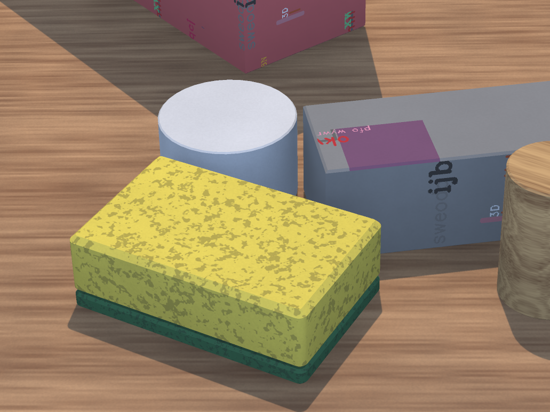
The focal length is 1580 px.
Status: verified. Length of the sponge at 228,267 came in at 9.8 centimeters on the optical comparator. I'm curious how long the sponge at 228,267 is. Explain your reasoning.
Real size ≈ 9.8 cm (your figure)
There's nothing to calculate: the length is 9.8 cm.
